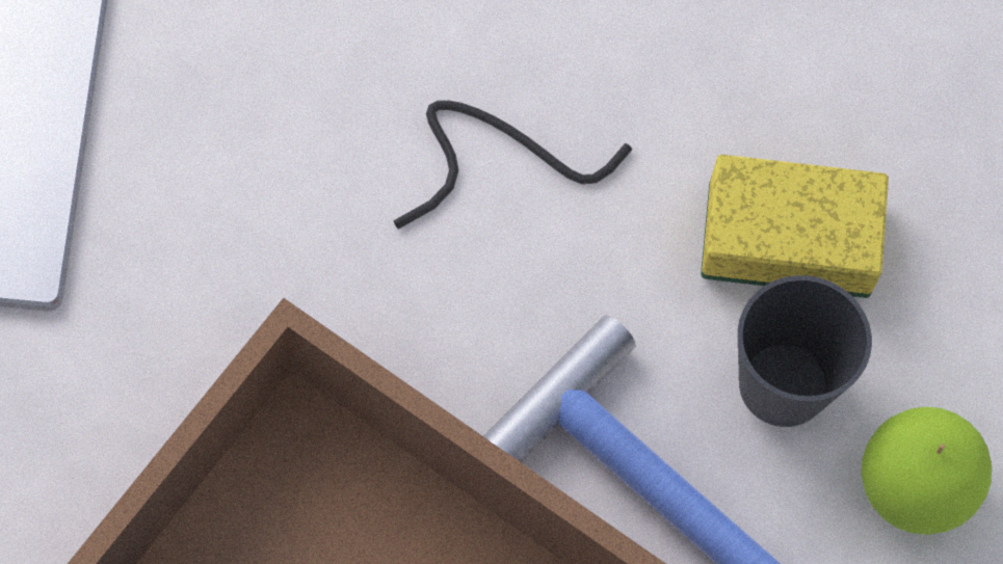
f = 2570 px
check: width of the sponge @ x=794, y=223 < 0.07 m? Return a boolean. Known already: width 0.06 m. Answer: True
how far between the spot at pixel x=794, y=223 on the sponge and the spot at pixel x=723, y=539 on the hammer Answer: Straight line: 0.17 m.
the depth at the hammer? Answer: 1.25 m from the camera.
